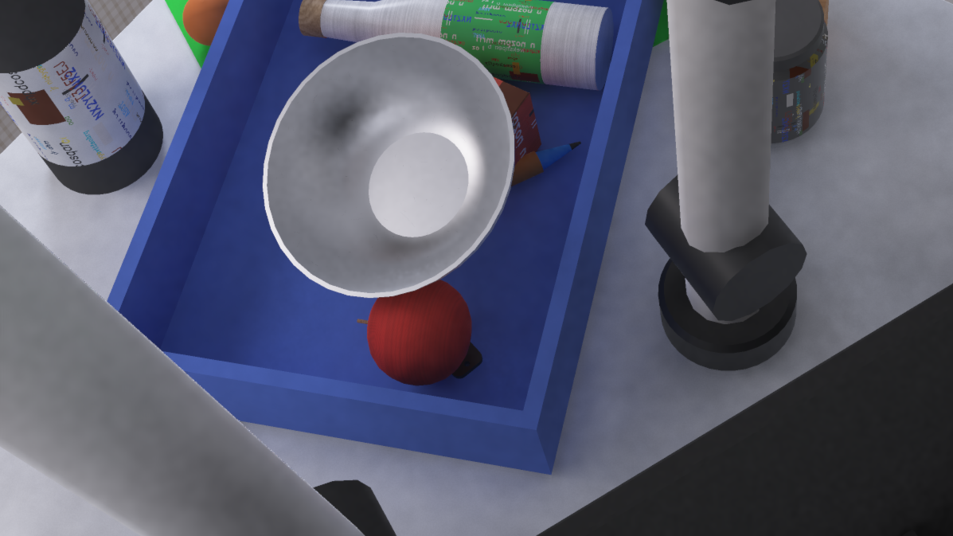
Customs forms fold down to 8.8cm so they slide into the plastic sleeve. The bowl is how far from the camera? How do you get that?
True size ≈ 16.9 cm
Edges: (263, 165), (513, 165)
Size in pixels = 513 − 263 = 250 px
Focal length ≈ 1530 px
Depth = focal length × true size / size in pixels = 1530 × 16.9 / 250 = 103.4 cm
